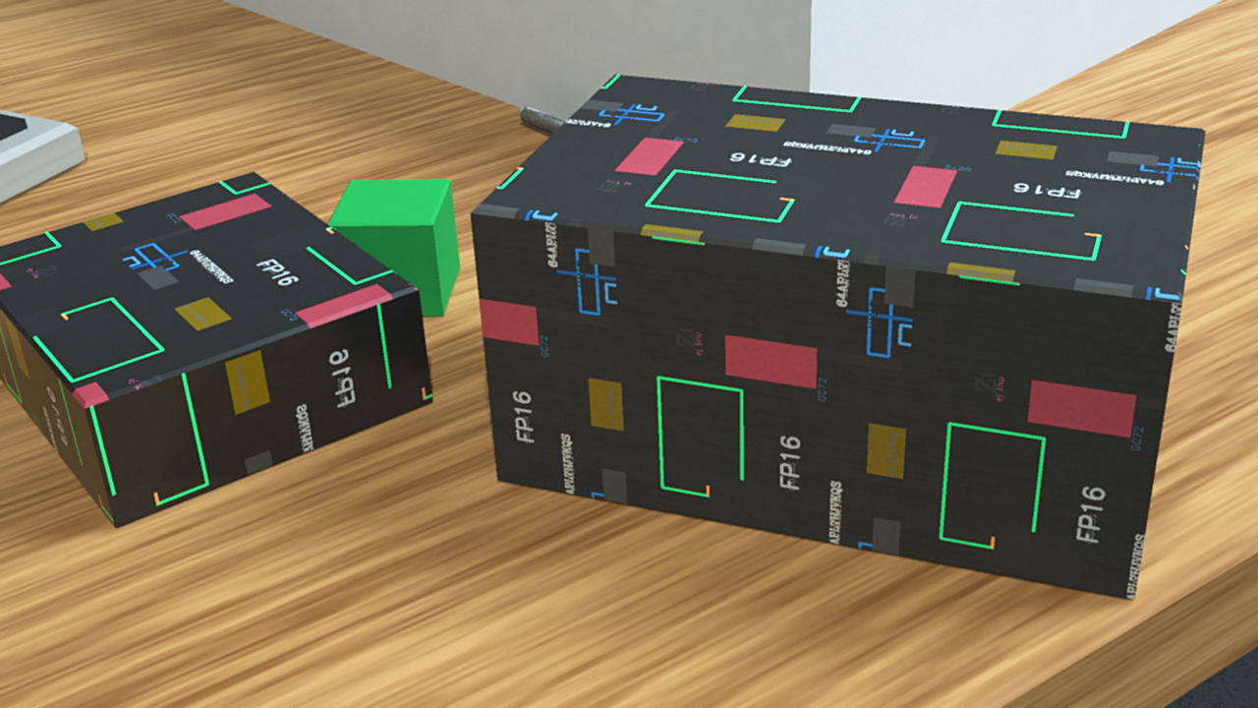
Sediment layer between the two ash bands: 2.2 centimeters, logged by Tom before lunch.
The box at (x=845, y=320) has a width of 12.1 centimeters.
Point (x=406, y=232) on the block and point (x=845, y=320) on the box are 13.1 centimeters apart.
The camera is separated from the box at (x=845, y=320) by 26 centimeters.
